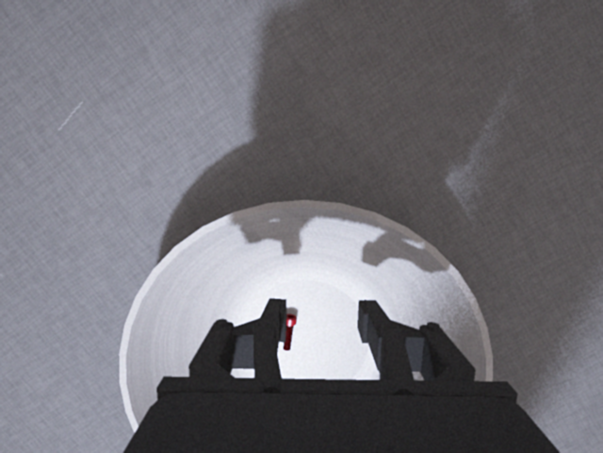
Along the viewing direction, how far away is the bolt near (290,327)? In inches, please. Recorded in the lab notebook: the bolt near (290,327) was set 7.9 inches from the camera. 7.9 inches from the camera.
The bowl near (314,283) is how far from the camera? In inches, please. That's 7.9 inches.
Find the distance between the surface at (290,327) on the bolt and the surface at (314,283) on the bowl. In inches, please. 1.1 inches
